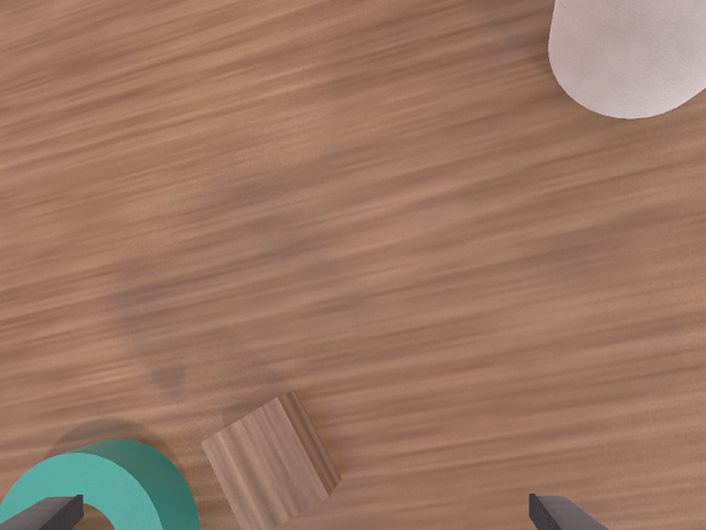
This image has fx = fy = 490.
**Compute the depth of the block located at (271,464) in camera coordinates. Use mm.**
138

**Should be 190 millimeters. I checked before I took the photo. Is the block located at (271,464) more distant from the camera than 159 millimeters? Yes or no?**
yes

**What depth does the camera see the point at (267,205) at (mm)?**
229

